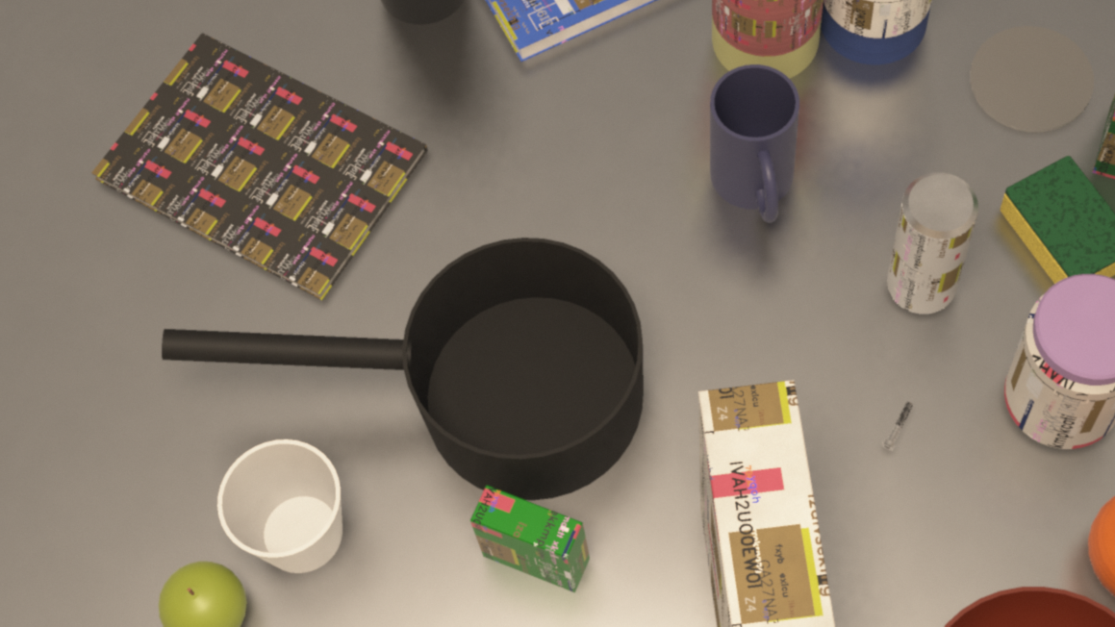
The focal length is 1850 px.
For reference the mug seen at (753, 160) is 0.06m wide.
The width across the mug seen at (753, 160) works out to 0.06m.
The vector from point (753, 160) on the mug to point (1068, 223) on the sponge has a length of 0.23m.
